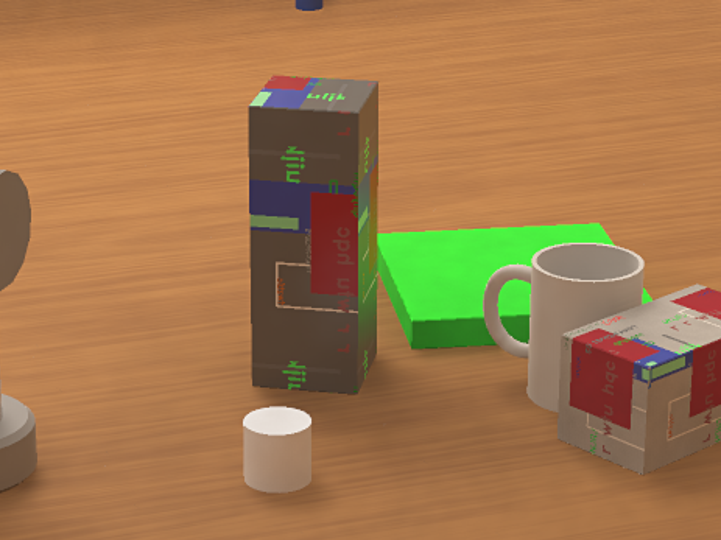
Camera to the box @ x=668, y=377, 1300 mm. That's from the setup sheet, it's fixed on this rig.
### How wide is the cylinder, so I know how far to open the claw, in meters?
0.03

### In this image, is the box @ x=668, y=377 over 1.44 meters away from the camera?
No.

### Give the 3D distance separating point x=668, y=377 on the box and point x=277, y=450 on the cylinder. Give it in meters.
0.21

